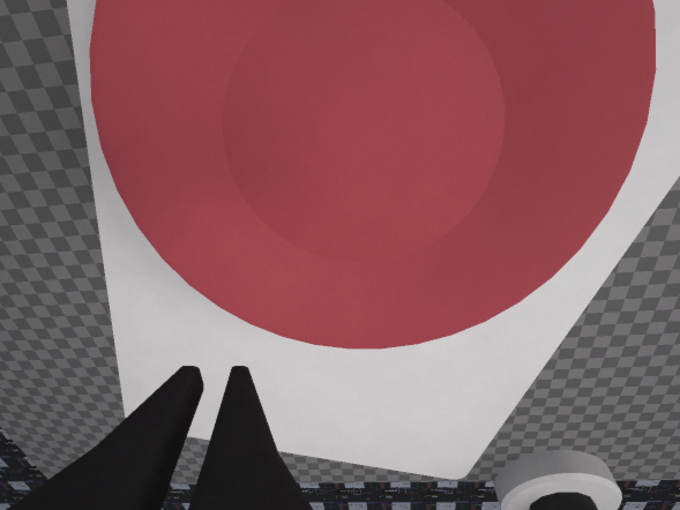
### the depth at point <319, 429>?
0.303 m

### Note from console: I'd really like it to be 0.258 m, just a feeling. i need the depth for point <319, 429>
0.303 m

